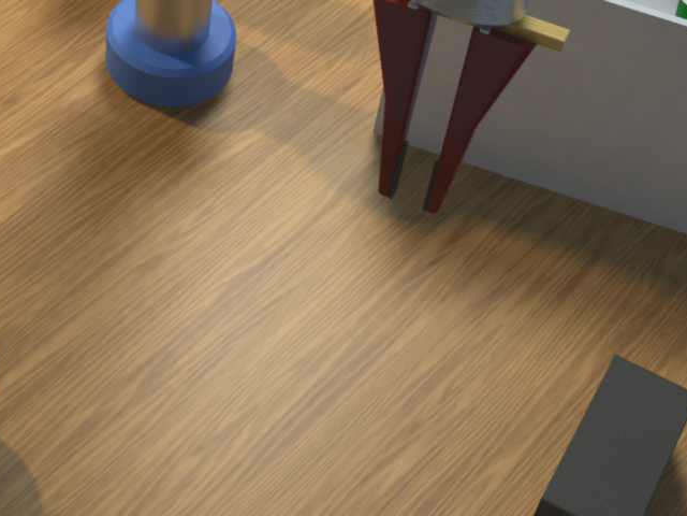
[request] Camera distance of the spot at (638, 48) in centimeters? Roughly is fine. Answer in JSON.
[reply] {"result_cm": 100}
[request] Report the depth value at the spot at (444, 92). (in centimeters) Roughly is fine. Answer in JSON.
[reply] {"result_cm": 108}
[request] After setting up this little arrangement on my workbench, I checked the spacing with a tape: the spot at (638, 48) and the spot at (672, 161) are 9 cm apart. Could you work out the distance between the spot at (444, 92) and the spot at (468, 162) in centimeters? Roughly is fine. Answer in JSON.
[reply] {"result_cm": 6}
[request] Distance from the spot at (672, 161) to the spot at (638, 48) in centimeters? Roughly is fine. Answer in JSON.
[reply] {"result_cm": 9}
